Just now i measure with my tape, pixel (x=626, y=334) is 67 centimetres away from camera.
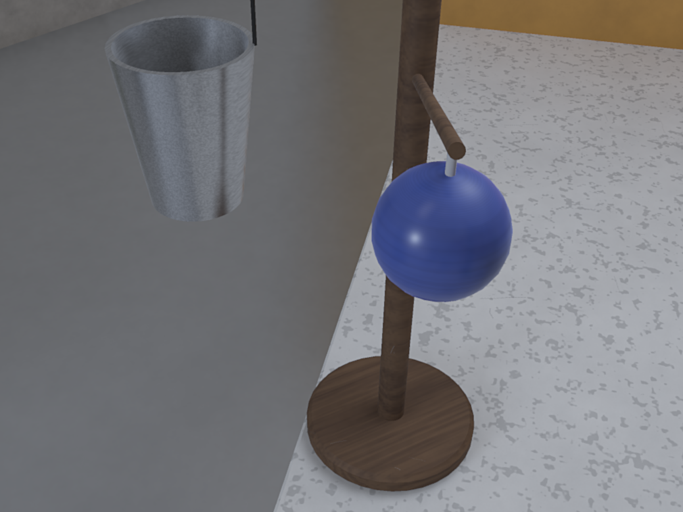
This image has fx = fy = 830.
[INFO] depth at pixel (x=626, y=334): 67 centimetres
